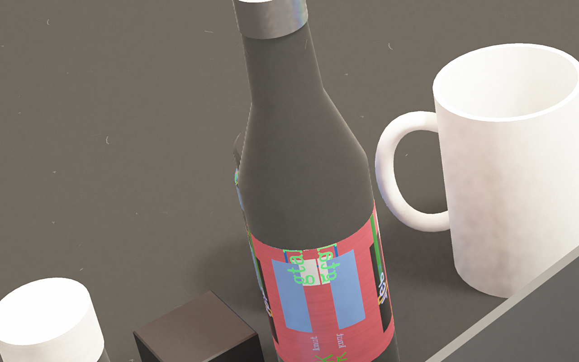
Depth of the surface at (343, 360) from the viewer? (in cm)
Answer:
about 61.6 cm
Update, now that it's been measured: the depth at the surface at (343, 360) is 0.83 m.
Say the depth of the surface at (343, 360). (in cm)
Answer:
83 cm
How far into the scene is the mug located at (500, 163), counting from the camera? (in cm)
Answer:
about 88.2 cm
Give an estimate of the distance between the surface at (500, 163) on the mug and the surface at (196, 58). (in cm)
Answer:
about 52.6 cm
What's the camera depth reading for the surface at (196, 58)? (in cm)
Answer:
about 133.8 cm
